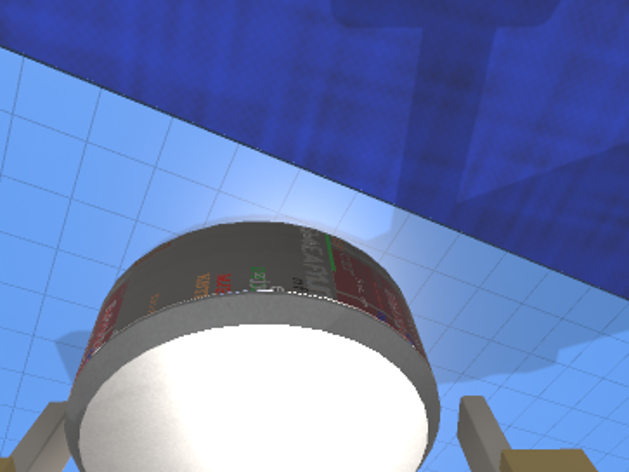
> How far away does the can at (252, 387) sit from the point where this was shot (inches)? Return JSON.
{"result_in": 4.4}
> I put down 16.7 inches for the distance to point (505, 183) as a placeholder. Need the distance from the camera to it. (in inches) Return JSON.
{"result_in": 5.2}
